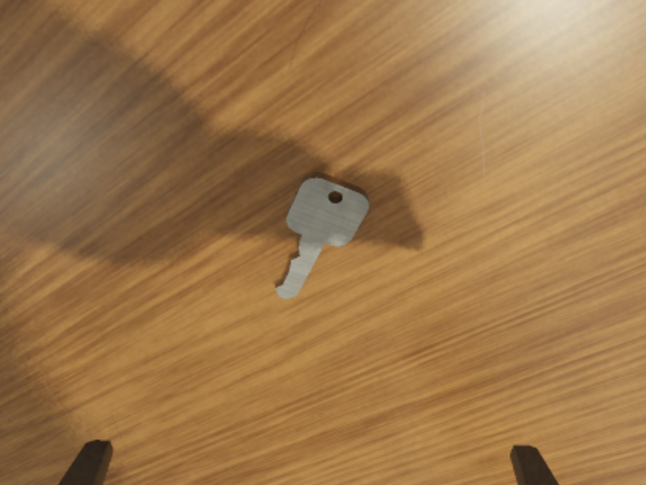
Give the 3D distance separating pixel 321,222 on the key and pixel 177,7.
around 64 mm

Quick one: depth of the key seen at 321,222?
around 151 mm

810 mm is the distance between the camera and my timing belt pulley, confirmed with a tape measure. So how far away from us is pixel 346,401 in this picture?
around 207 mm

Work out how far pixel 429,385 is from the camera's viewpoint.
around 198 mm

